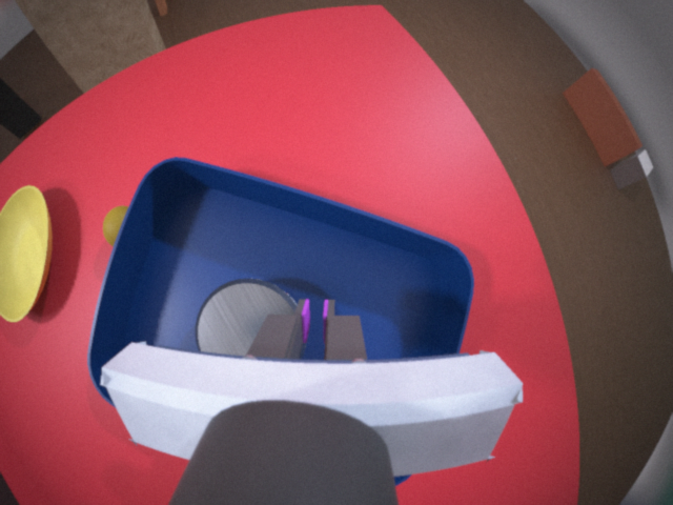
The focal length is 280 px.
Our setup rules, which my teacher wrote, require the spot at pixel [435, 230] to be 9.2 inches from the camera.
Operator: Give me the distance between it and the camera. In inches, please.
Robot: Roughly 10.2 inches
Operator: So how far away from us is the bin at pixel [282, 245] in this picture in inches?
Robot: Roughly 9.2 inches
